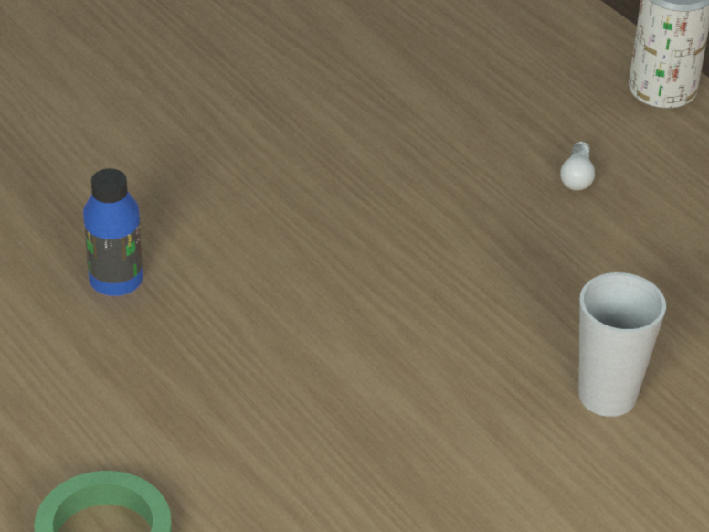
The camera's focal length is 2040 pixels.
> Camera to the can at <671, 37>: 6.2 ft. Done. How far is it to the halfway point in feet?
3.1 ft
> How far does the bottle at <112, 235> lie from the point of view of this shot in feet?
5.6 ft
